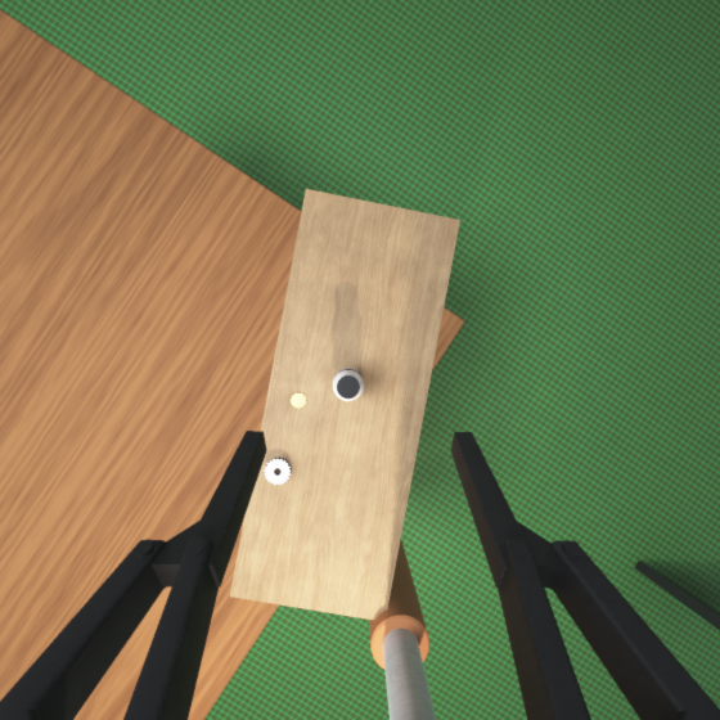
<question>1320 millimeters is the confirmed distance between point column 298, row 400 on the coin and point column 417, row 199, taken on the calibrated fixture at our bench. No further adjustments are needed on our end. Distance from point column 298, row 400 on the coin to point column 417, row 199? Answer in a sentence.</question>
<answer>The distance from point column 298, row 400 on the coin to point column 417, row 199 is 1320 millimeters.</answer>
